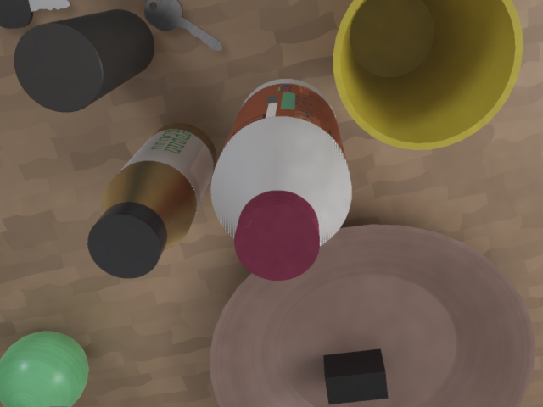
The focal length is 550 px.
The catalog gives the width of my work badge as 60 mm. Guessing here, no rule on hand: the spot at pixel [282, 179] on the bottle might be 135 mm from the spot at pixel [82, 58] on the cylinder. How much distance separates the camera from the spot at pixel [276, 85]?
306 mm from the camera.
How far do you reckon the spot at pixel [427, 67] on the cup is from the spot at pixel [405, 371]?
I'd say 218 mm.
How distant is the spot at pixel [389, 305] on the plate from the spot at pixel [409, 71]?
They're about 158 mm apart.
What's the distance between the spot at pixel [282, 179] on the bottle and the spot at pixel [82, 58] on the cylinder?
It comes to 101 mm.
